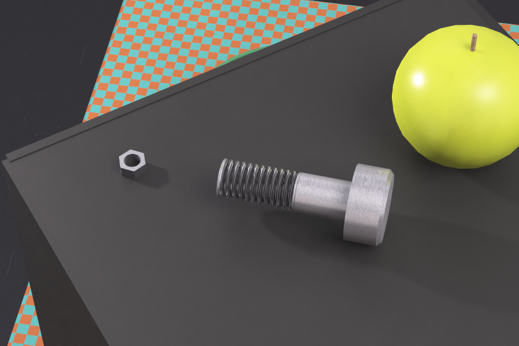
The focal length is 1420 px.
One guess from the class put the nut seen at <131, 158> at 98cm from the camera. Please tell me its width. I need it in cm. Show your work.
Depth ~ 72.4 cm
Opposite edges: (120, 166), (145, 162)
Size in pixels = sqrt((145 - 120)**2 + (166 - 162)**2) = 25 px
True size = depth * size in pixels / focal length = 72.4 * 25 / 1420 = 1.3 cm
